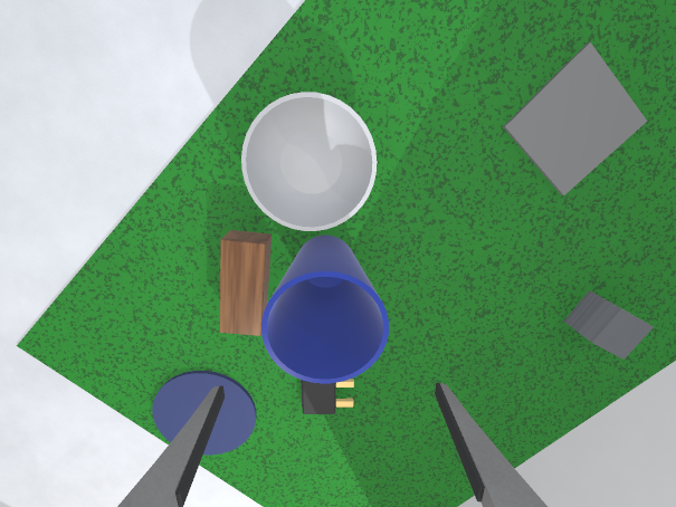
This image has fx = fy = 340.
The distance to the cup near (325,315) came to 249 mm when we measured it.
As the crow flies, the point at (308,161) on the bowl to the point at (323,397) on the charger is 207 mm.
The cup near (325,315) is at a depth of 249 mm.
